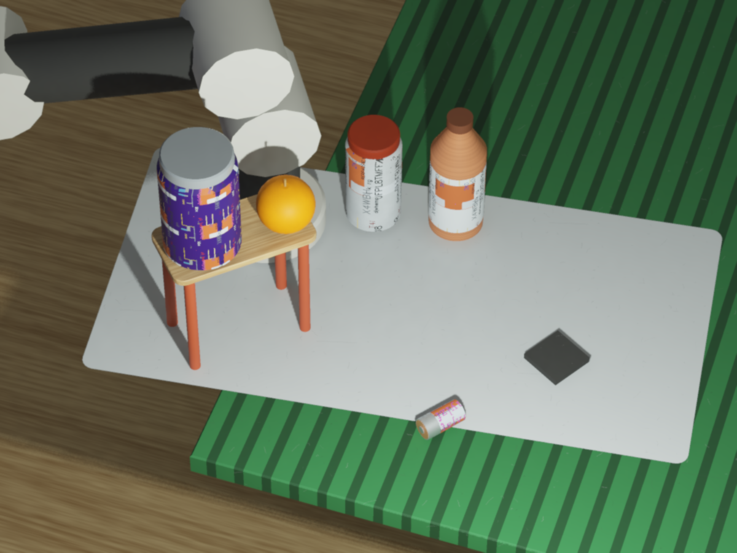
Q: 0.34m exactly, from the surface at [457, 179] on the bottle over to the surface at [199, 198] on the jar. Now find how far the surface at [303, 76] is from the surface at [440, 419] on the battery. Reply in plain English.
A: Measured point to point, the surface at [440, 419] on the battery and the surface at [303, 76] are 1.28m apart.
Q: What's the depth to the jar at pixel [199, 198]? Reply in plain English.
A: The jar at pixel [199, 198] has a depth from the camera of 2.55m.
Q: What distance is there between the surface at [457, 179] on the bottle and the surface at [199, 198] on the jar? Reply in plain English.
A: The distance from the surface at [457, 179] on the bottle to the surface at [199, 198] on the jar is 0.34m.
